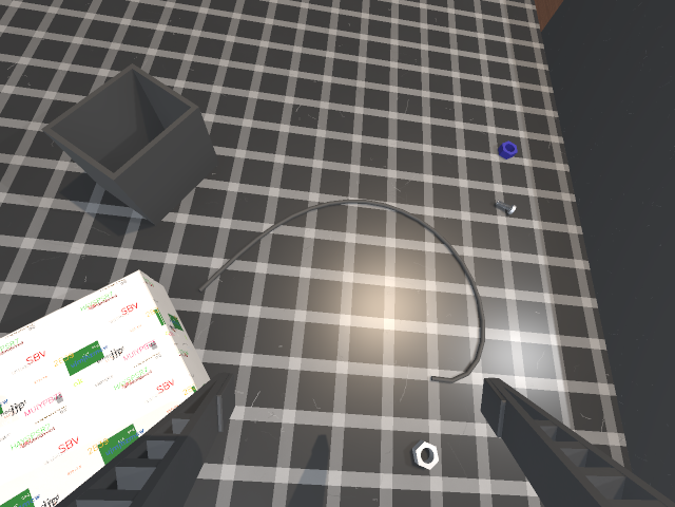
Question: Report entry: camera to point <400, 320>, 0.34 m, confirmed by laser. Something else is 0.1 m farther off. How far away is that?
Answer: That comes to 0.44 m.

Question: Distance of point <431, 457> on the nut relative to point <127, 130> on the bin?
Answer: I get 0.431 m.

